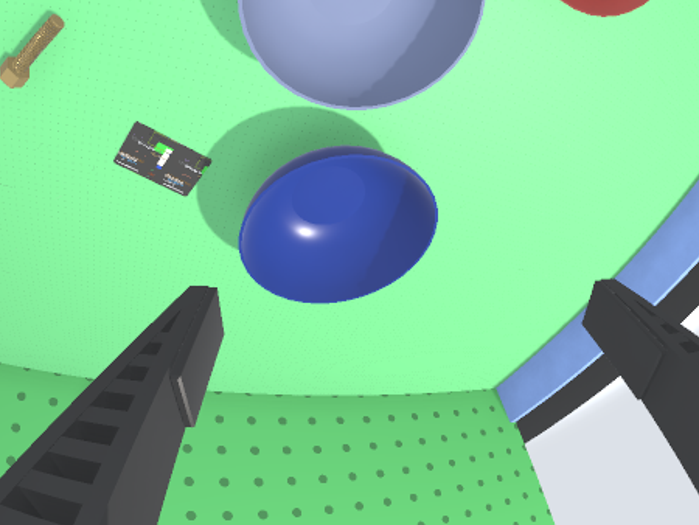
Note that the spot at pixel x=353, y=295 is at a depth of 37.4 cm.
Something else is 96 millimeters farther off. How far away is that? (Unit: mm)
470 millimeters.
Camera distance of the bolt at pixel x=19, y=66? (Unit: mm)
196 millimeters.
